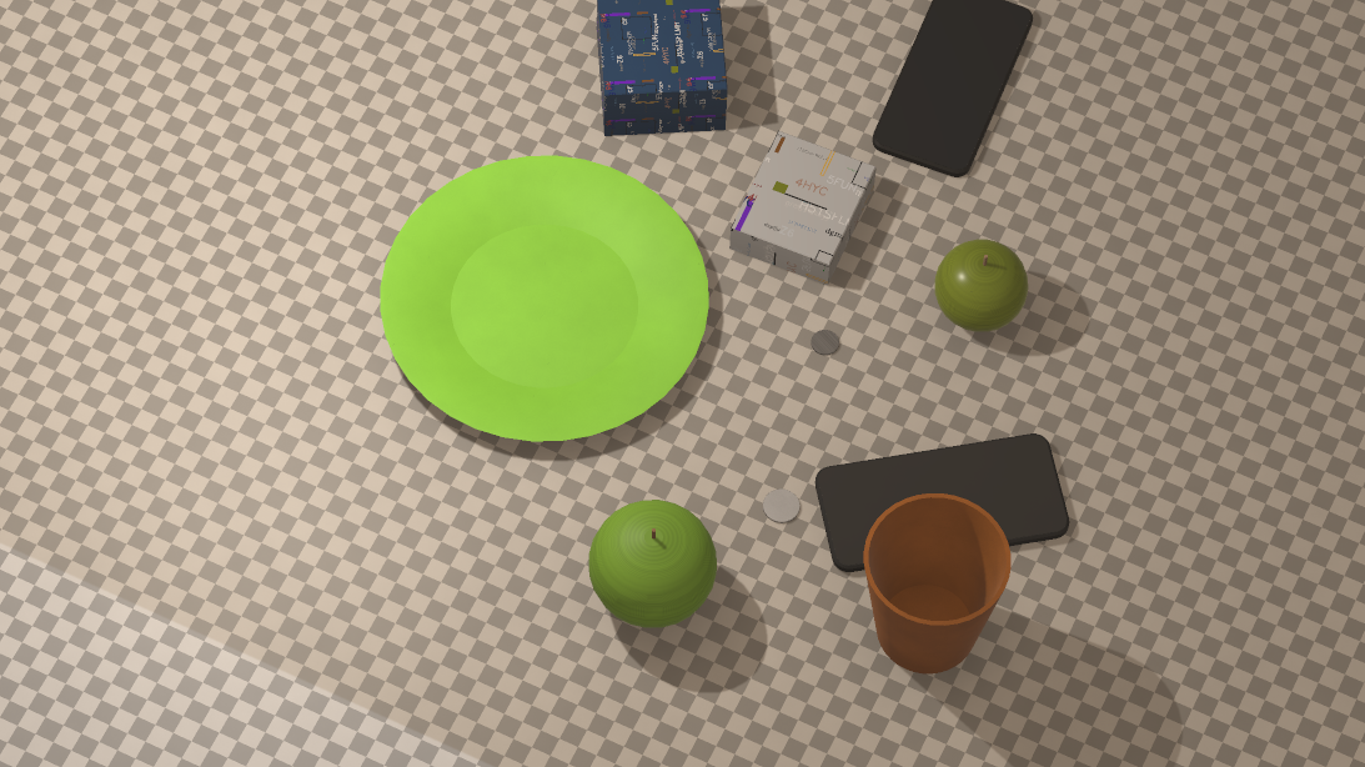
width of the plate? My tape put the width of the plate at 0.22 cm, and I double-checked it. It looks closer to 0.22 m, so I'd double-check that 0.22 cm.
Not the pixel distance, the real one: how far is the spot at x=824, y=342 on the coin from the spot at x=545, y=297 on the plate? 0.19 m
